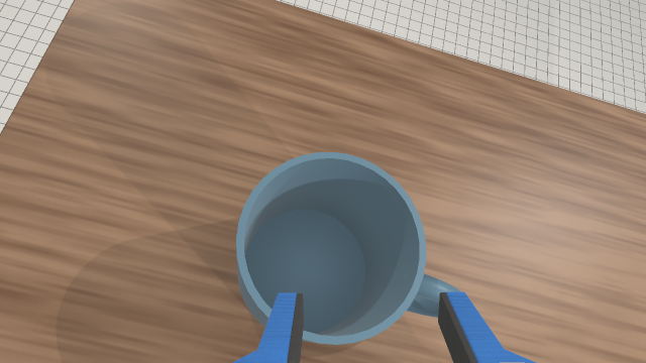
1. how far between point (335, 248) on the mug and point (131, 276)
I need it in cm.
11.7cm
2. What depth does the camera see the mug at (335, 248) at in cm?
25.9cm
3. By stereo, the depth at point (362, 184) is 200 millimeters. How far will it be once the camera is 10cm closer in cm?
10cm
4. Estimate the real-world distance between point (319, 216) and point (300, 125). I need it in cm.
6.3cm
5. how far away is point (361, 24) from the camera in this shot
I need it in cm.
134.7cm
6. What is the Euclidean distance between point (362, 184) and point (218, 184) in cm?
10cm
